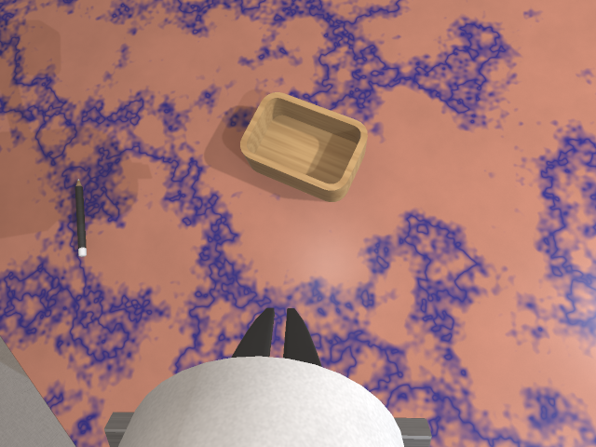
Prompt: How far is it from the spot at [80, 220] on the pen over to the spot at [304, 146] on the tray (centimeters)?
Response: About 24.7 centimeters.

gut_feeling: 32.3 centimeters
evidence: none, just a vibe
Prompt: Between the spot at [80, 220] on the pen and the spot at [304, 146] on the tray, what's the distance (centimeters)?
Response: roughly 24.7 centimeters

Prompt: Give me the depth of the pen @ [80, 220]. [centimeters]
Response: The pen @ [80, 220] sits about 39.7 centimeters away.

